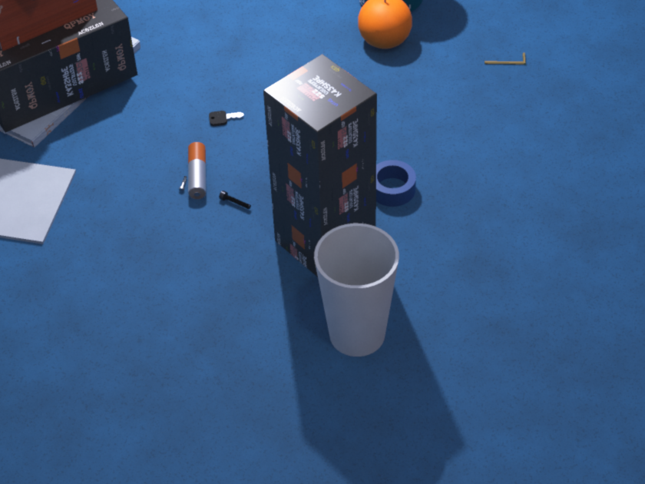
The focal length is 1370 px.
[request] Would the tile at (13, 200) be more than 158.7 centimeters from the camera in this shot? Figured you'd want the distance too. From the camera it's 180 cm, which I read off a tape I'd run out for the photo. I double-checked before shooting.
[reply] Yes.
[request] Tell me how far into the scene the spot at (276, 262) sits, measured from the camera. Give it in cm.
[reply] 172.6 centimeters.
